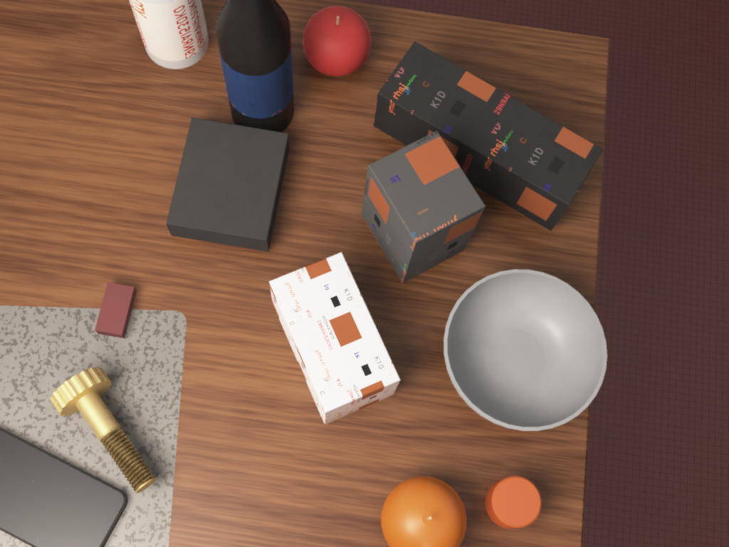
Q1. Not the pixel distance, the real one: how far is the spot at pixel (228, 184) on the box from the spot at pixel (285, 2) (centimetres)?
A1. approx. 21.8 centimetres

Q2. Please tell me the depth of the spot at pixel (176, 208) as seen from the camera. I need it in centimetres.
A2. approx. 78.2 centimetres

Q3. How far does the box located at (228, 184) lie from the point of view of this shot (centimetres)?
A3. approx. 79.1 centimetres

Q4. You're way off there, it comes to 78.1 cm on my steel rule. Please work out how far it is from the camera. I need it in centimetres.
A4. 78.1 centimetres

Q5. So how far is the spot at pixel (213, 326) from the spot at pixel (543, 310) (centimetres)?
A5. approx. 28.8 centimetres

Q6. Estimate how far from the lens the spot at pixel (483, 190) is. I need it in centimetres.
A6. approx. 82.5 centimetres

